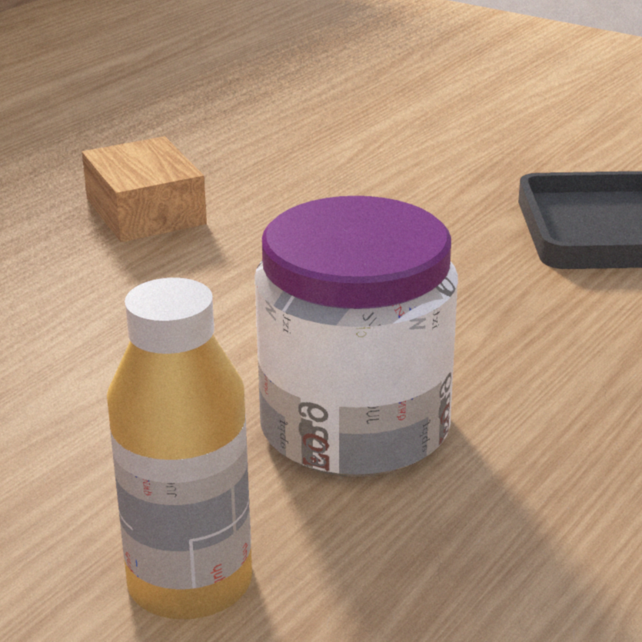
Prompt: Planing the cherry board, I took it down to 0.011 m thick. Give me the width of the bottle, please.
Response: 0.048 m

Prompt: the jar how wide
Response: 0.084 m

